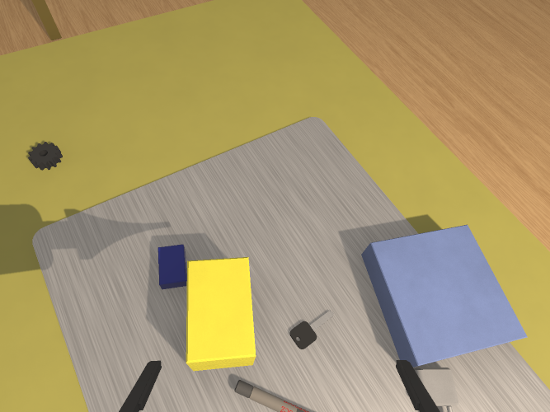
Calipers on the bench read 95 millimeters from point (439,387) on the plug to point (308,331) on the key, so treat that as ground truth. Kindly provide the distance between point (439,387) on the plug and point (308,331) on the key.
It comes to 95 millimeters.
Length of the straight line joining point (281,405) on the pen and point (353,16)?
1498 millimeters
